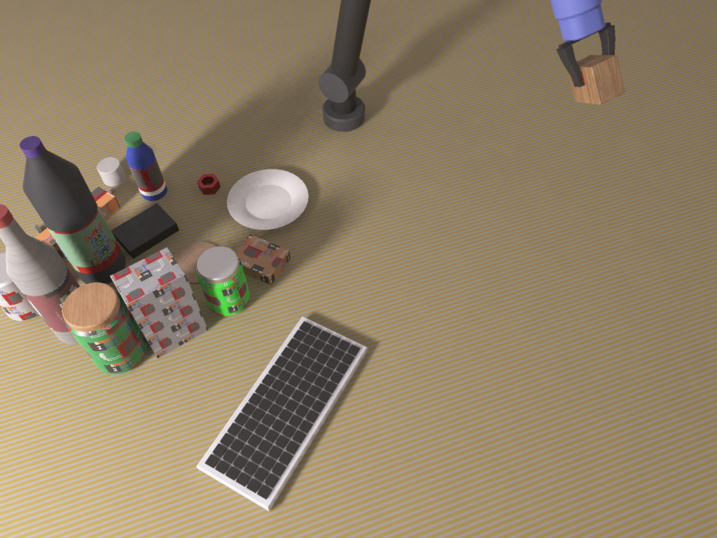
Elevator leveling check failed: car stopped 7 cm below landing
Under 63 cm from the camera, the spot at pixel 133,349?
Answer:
No.
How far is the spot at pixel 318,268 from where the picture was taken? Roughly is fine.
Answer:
119 cm.
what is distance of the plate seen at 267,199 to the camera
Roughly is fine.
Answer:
128 cm.
